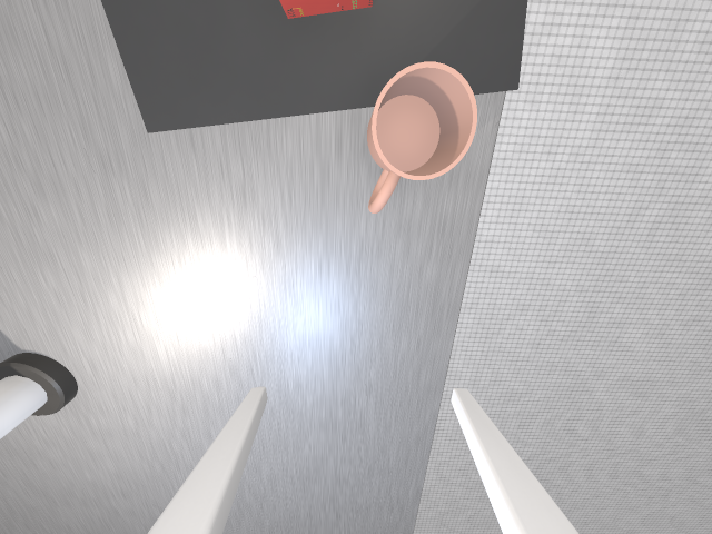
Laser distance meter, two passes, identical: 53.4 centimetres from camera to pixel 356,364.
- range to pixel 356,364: 53.4 centimetres.
